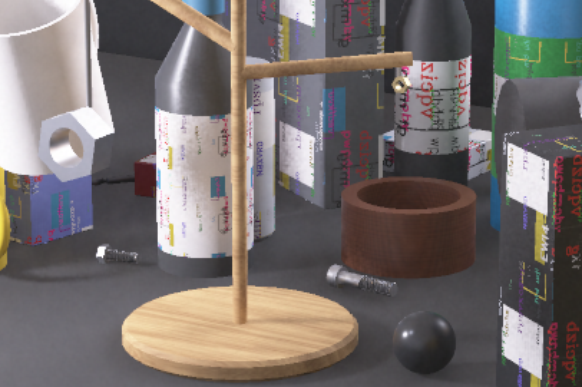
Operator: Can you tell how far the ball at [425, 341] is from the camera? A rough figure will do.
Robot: Seen from the camera, the ball at [425, 341] lies at a depth of 138 centimetres.
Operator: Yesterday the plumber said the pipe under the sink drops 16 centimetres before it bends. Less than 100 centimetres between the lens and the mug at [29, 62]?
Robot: No.
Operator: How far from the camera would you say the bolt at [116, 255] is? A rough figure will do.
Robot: The distance between the lens and the bolt at [116, 255] is 161 centimetres.
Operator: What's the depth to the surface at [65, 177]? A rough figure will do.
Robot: The camera is separated from the surface at [65, 177] by 133 centimetres.
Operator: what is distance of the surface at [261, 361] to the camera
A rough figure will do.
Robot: The depth of the surface at [261, 361] is 138 centimetres.
